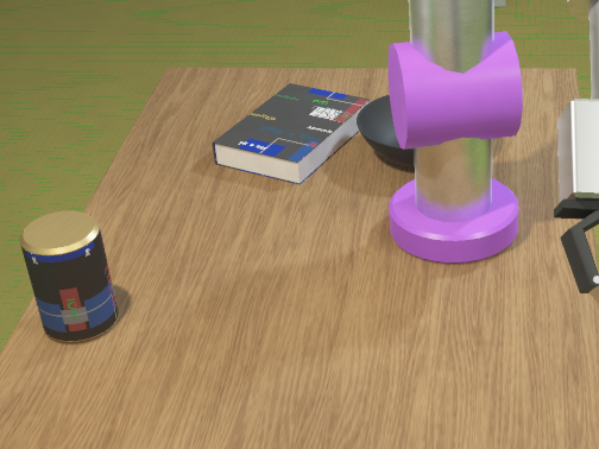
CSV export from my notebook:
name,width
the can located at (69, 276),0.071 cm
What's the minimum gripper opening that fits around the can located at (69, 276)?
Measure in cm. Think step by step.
0.071 cm can't be right, so I'll go by the picture.
Depth ≈ 106.4 cm
Edges: (32, 286), (107, 267)
Size in pixels = √((107 - 32)² + (286 - 267)²) = 77 px
Focal length ≈ 1120 px
Real size = depth · size in pixels / focal length = 106.4 · 77 / 1120 = 7.3 cm
